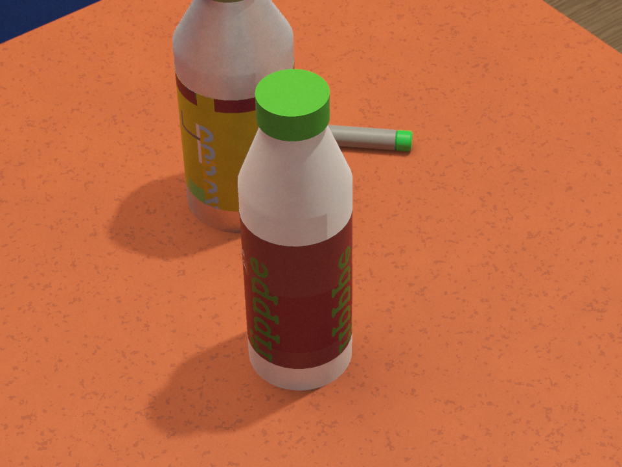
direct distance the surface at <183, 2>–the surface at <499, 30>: 18.8 centimetres.
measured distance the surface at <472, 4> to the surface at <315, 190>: 32.6 centimetres.
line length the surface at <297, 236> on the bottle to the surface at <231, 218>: 14.1 centimetres.
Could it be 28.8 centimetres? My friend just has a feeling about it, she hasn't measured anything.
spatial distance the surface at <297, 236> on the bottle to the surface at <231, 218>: 14.1 centimetres.
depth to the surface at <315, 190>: 64.9 centimetres.
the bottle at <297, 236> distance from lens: 65.9 centimetres.
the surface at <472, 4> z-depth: 93.8 centimetres.
